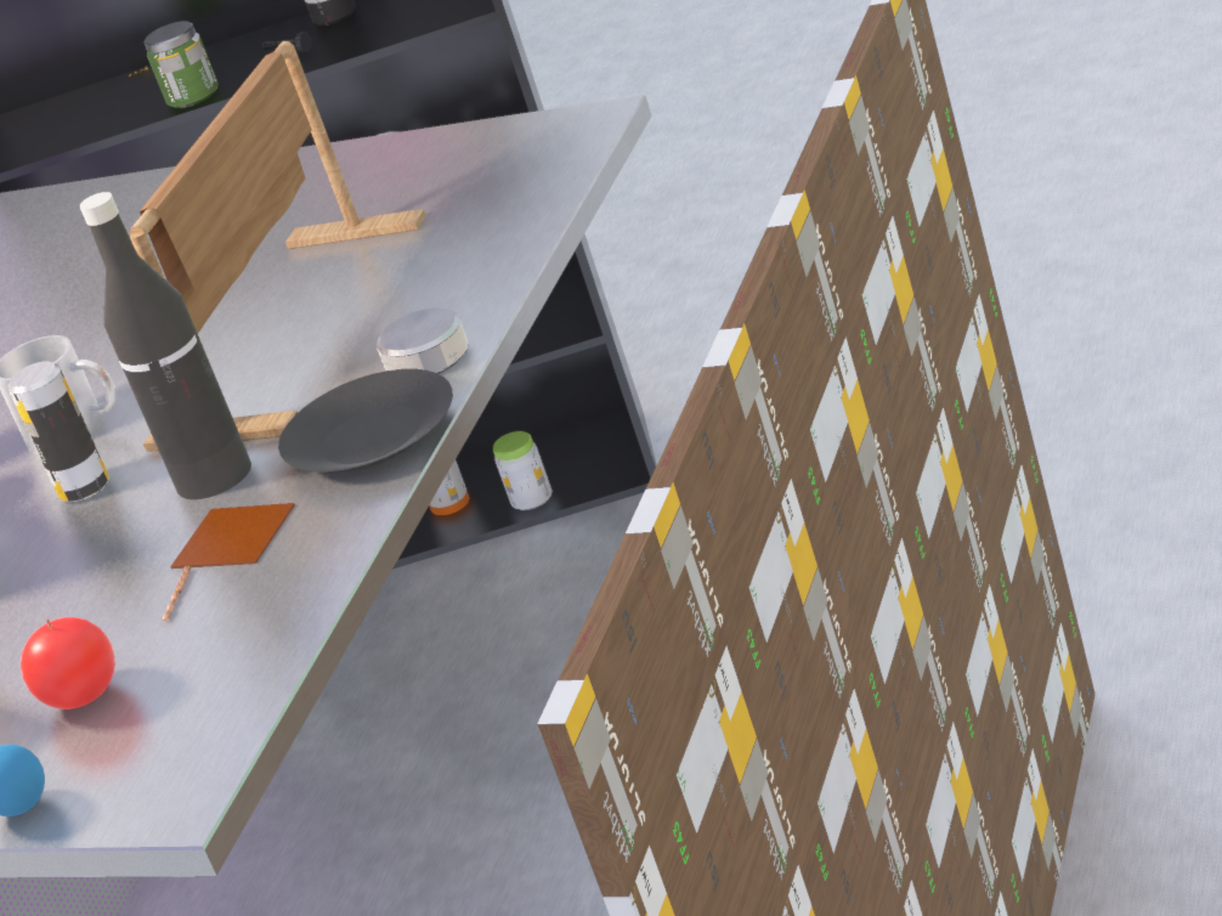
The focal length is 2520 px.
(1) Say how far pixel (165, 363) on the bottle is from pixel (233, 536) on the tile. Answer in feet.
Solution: 0.6 feet.
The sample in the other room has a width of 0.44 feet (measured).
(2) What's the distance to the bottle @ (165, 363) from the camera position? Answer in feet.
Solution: 7.5 feet.
